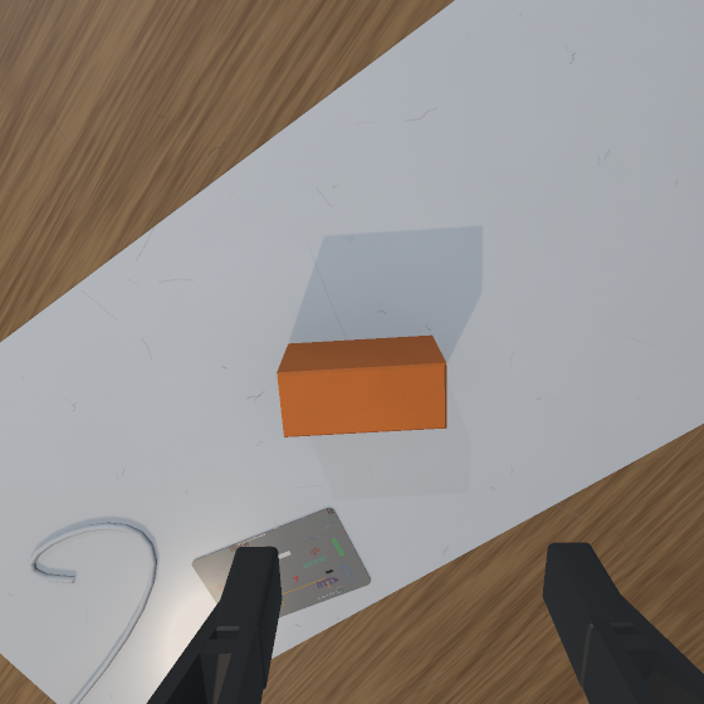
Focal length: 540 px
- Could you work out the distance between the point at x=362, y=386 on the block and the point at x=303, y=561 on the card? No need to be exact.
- Close to 13 centimetres.
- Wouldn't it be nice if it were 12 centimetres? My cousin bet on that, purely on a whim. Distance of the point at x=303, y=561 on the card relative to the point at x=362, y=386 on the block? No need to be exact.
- Somewhere around 13 centimetres.
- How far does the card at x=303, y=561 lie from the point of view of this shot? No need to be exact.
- The card at x=303, y=561 sits about 30 centimetres away.
